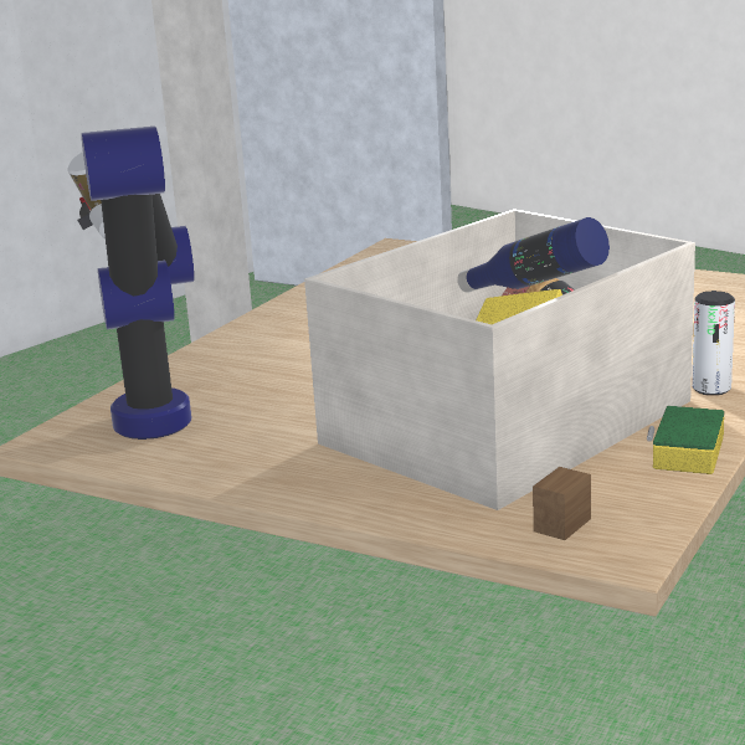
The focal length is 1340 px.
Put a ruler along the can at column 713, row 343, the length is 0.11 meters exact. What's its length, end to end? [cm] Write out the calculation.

True size = 11.0 cm (as stated)
There's nothing to calculate: the length is 11.0 cm.
